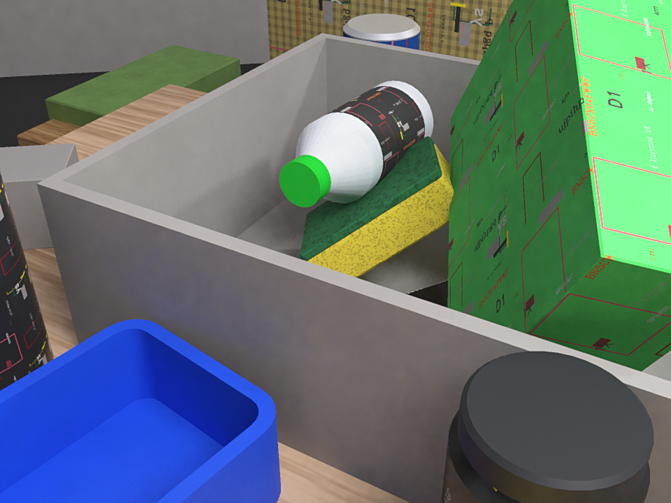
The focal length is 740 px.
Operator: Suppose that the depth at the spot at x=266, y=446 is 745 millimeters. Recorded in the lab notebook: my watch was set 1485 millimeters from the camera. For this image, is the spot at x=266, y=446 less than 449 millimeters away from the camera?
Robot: no
